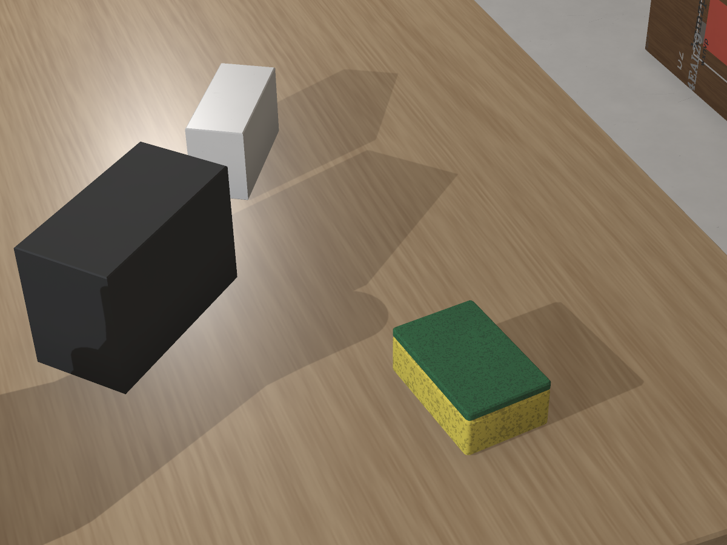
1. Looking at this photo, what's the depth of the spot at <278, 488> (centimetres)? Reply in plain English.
77.9 centimeters, roughly.
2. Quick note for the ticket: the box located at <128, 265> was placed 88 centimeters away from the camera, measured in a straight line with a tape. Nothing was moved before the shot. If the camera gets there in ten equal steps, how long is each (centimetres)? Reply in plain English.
Going by the figure you gave, it's 8.8 centimeters.
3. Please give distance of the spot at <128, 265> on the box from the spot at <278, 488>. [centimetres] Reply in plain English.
It comes to 17.1 centimeters.
